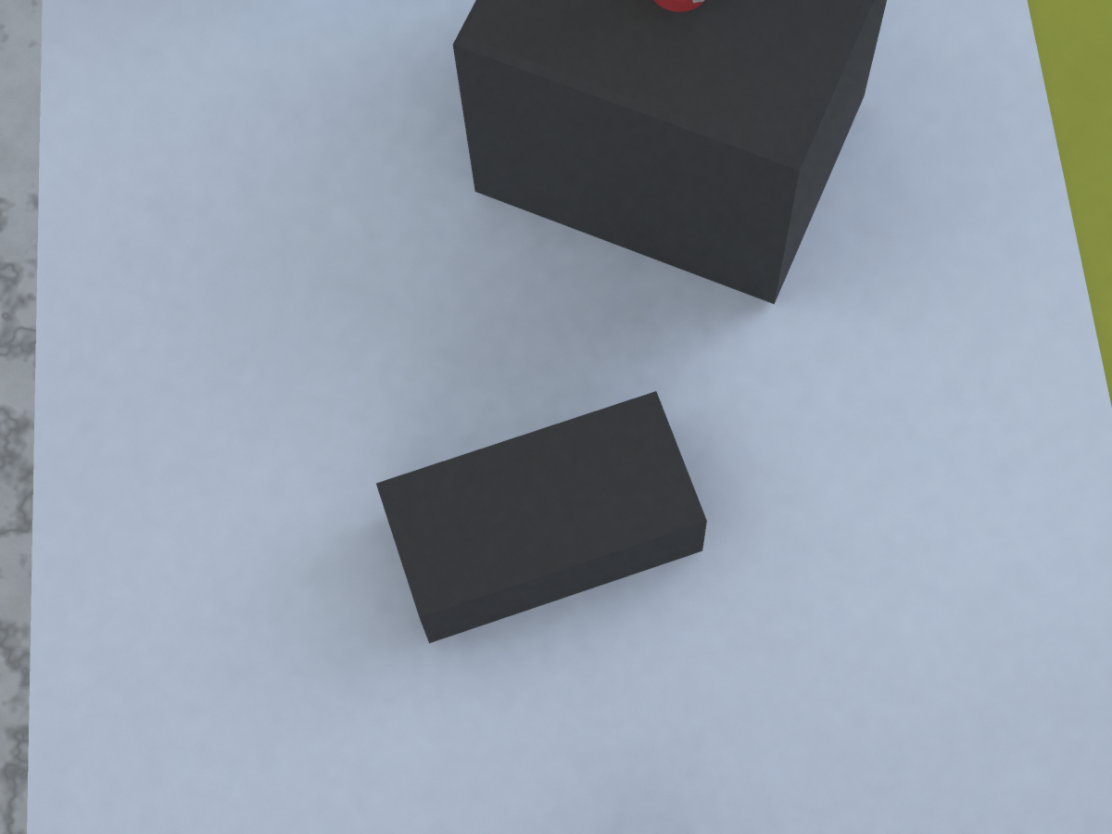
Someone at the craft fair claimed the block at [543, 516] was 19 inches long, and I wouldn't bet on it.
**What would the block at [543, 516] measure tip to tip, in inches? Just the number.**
3

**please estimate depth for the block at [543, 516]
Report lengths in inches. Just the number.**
18.8

